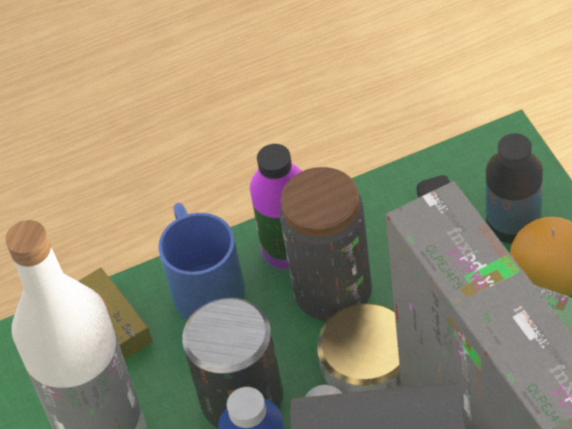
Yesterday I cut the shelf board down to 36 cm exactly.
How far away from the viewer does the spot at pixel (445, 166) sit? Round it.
Approximately 157 cm.

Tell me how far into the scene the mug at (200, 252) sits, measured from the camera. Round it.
Approximately 151 cm.

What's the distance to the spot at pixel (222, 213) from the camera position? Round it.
Approximately 235 cm.

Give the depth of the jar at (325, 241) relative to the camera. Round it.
Approximately 137 cm.

